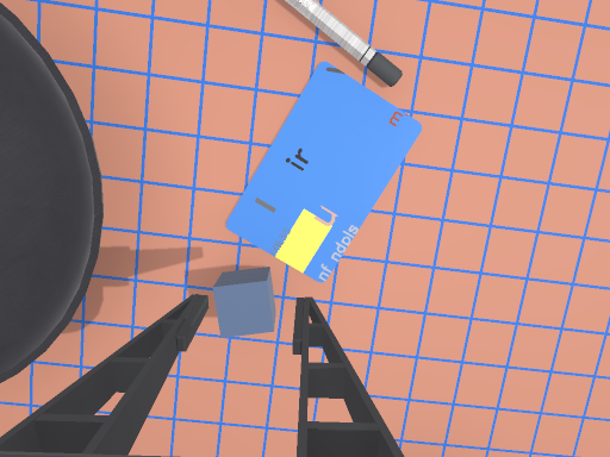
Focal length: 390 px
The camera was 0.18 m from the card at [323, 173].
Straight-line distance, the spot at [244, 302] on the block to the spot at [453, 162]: 0.11 m.
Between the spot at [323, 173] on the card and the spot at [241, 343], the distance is 0.09 m.
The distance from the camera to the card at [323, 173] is 0.18 m.
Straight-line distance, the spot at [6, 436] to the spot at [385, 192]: 0.16 m.
